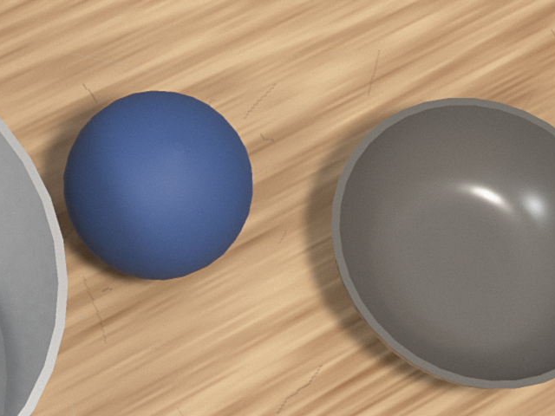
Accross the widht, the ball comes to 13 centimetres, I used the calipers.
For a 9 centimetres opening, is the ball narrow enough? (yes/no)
No
